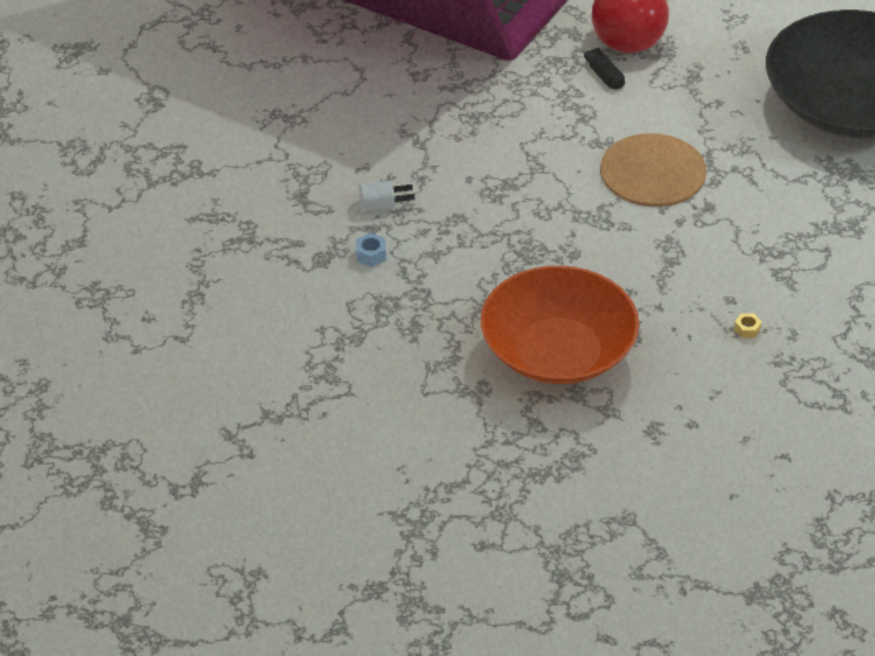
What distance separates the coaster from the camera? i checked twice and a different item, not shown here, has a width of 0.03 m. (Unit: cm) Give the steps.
Physical size ~ 9.5 cm
Edges: (600, 169), (706, 169)
Apparent size = 706 - 600 = 106 px
Focal length ~ 2290 px
Distance from the camera = focal length * physical size / apparent size = 2290 * 9.5 / 106 = 205.2 cm
